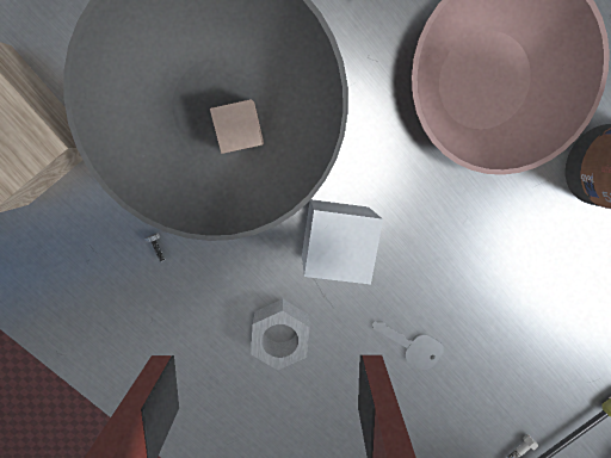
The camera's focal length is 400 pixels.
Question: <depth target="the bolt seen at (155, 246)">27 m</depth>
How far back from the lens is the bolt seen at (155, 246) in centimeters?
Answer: I think there's been a mix-up: it looks like 27 cm, not 27 m.

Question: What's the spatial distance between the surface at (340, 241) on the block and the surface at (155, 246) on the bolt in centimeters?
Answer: Approx. 12 cm.

